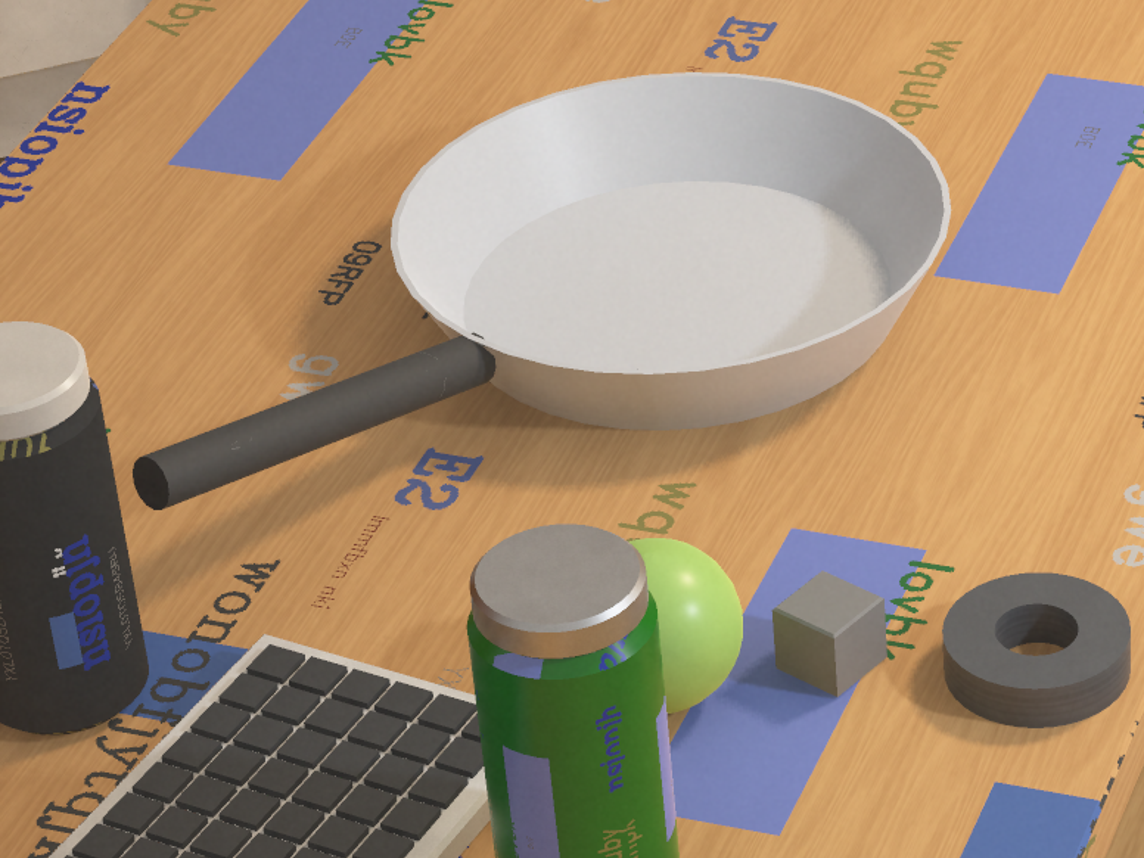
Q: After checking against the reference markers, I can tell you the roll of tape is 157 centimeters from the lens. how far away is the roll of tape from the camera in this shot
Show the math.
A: Distance = 157.0 cm (as stated)
So the depth is 157.0 cm.
